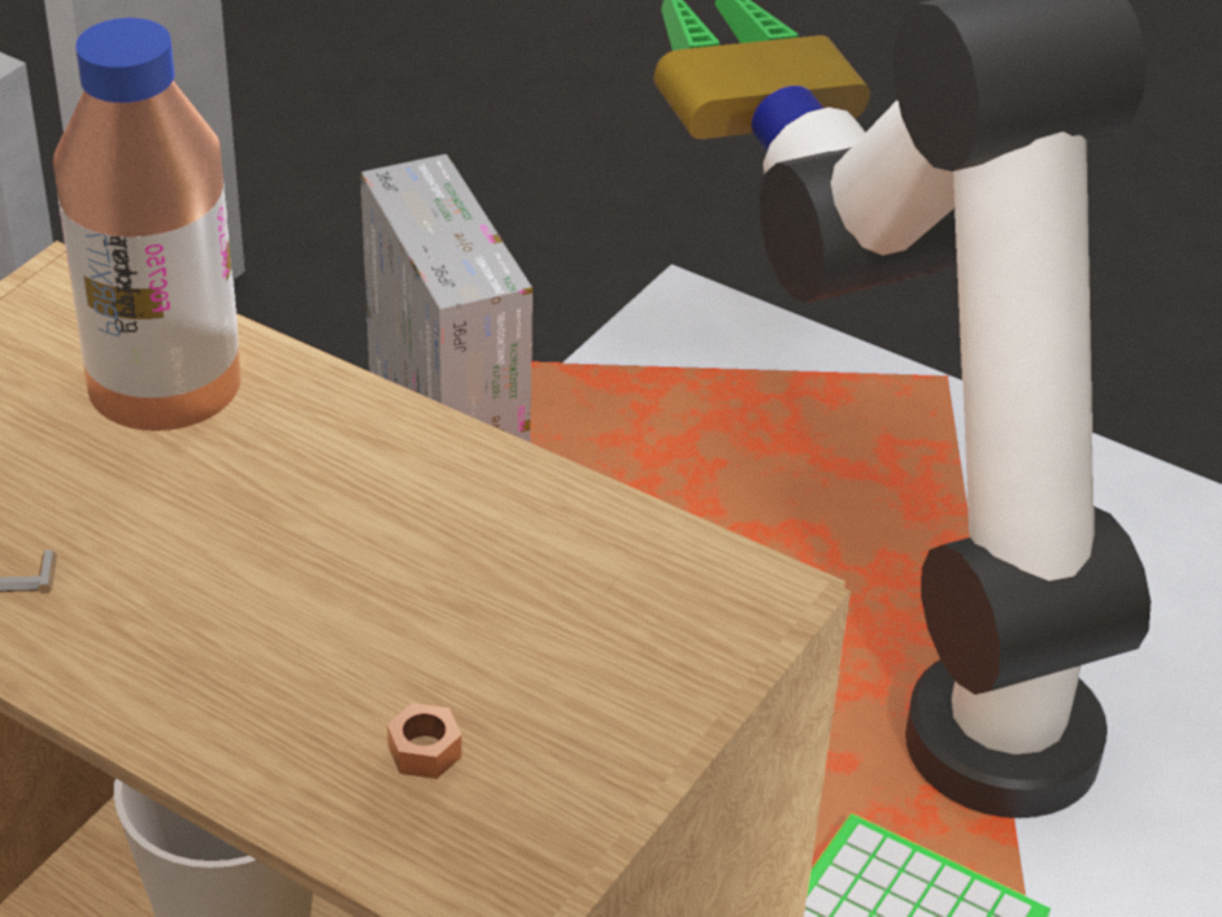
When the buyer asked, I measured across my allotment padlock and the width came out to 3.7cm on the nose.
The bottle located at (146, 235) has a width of 5.3cm.
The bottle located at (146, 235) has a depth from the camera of 73.5cm.
